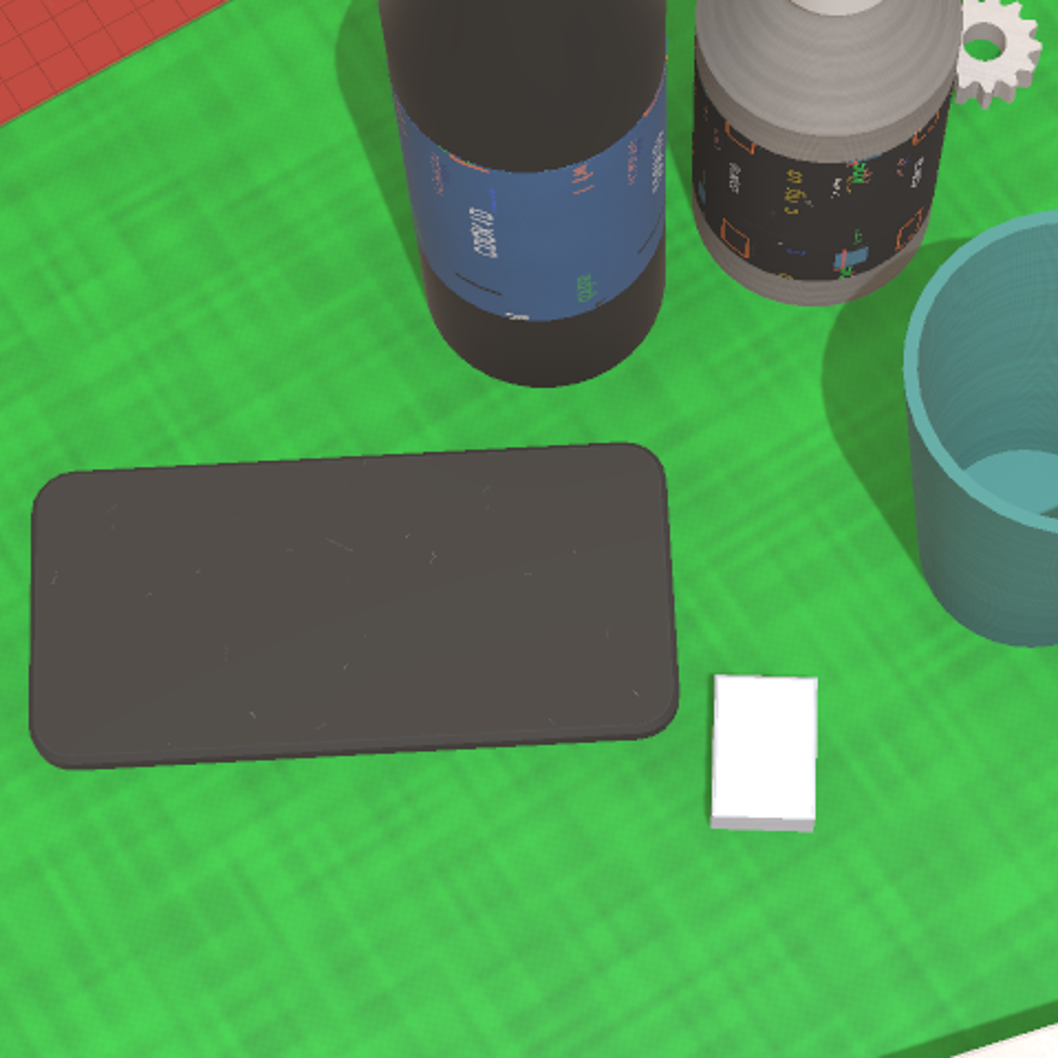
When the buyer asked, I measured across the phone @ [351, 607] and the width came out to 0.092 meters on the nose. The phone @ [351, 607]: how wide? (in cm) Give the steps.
Real size = 9.2 cm (as stated)
There's nothing to calculate: the width is 9.2 cm.
